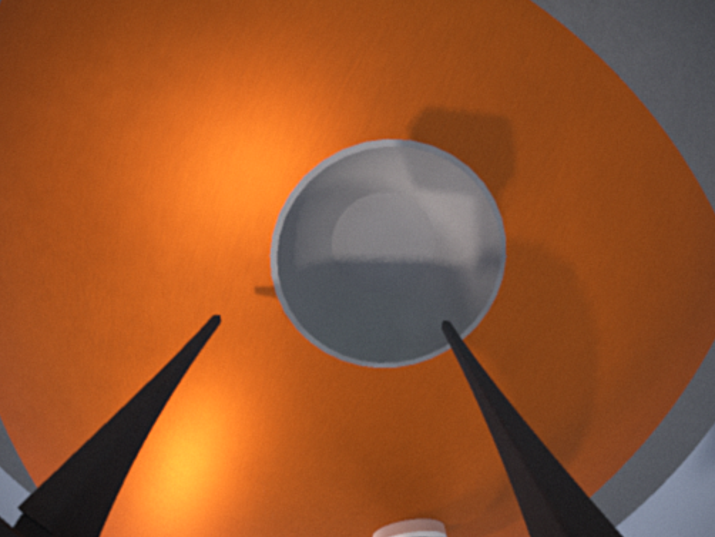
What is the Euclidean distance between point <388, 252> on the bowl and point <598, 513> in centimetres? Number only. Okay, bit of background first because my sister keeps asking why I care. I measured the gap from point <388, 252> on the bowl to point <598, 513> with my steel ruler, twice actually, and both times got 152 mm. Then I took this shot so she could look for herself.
15.2
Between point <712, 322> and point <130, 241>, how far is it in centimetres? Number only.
61.5
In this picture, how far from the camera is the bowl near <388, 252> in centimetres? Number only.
17.4
